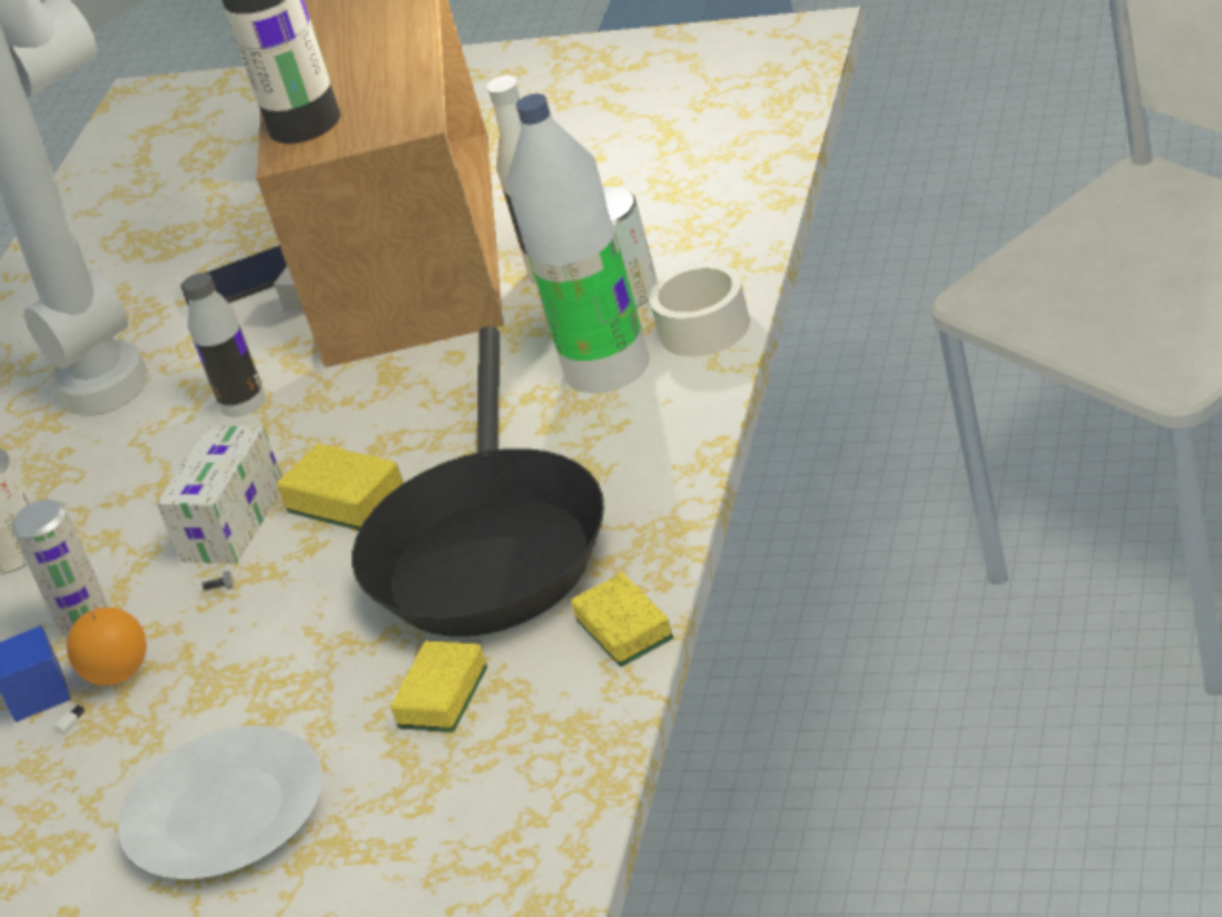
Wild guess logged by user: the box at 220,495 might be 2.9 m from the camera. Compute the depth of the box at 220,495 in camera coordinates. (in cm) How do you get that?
Physical size ≈ 15.1 cm
Edge pixels: (180, 560), (263, 427)
Size in pixels = √((263 - 180)² + (560 - 427)²) = 157 px
Focal length ≈ 2870 px
Distance = focal length × physical size / size in pixels = 2870 × 15.1 / 157 = 276.0 cm
